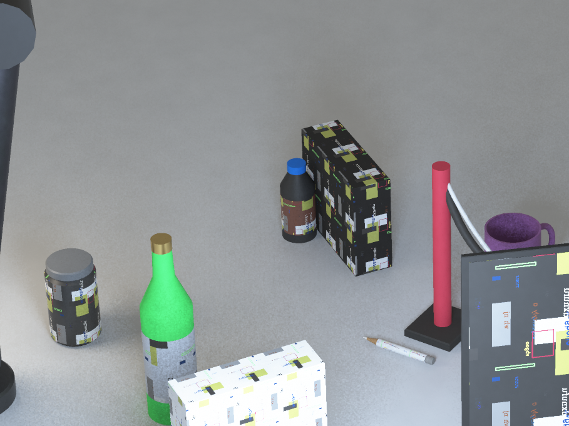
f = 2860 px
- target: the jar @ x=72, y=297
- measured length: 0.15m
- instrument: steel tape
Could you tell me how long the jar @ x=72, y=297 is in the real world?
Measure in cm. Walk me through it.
True size ~ 15.0 cm (your figure)
So the length is 15.0 cm.
